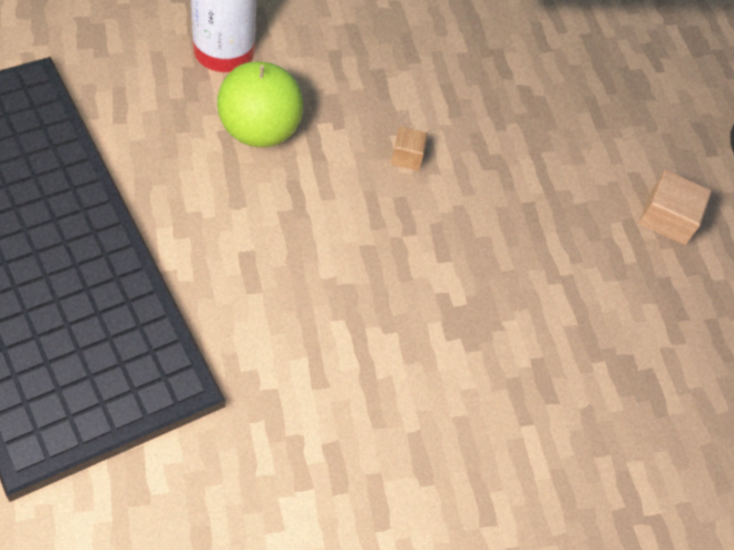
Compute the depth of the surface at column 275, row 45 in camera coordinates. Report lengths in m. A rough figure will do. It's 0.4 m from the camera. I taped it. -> 0.4 m
